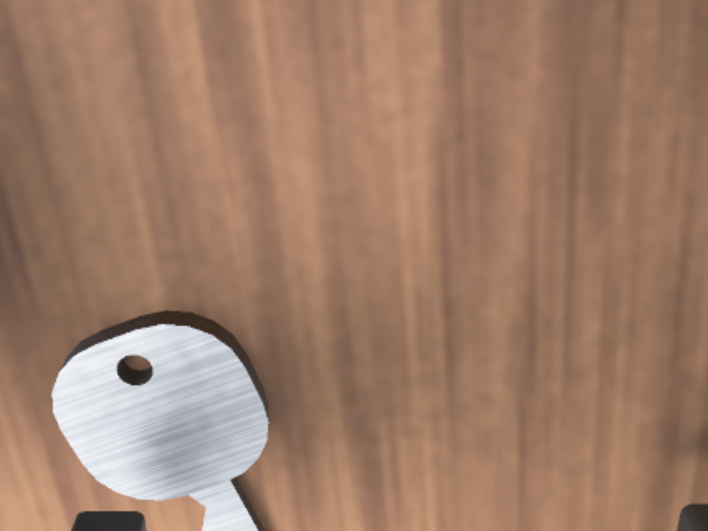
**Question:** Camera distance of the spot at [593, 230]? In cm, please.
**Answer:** 9.1

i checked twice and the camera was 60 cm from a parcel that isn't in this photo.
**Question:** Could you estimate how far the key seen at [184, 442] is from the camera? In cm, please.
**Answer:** 9.6

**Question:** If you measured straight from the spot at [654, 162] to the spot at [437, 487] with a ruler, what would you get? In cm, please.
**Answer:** 4.7

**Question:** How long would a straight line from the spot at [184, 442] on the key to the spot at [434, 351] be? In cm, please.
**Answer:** 3.1

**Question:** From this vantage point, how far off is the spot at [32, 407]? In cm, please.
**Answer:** 9.6

